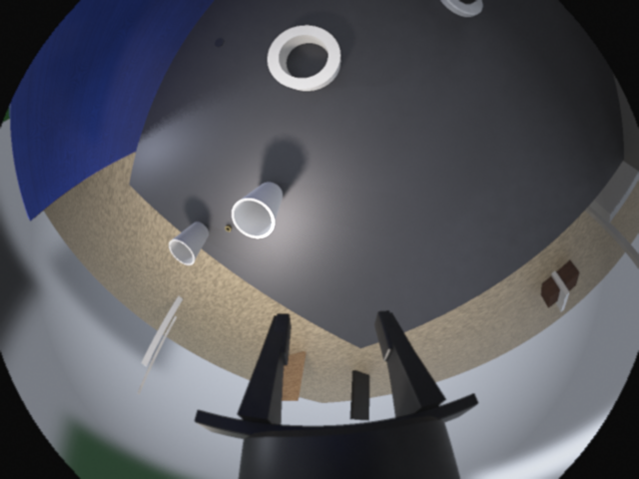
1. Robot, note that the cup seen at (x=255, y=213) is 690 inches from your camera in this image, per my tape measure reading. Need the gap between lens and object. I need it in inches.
I think there's been a mix-up: it looks like 16.1 inches, not 690 inches.
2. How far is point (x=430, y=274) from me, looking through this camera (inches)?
20.4 inches.
